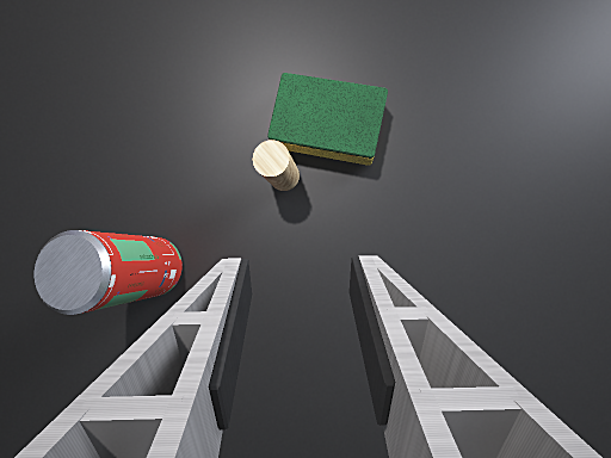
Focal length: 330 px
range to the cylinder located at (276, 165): 12 in
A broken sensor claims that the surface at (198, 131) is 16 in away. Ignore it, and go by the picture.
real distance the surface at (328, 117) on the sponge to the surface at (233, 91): 5 in
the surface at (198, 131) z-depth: 15 in
